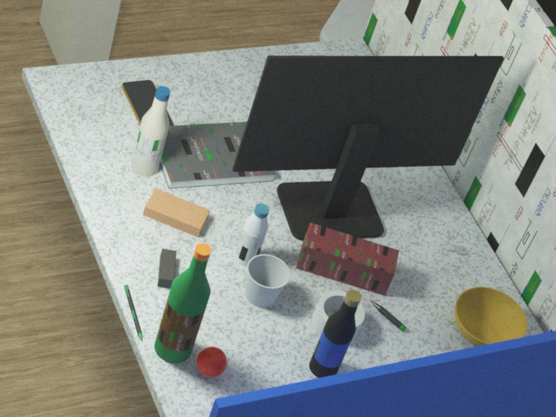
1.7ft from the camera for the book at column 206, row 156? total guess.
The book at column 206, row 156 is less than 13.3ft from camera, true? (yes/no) yes
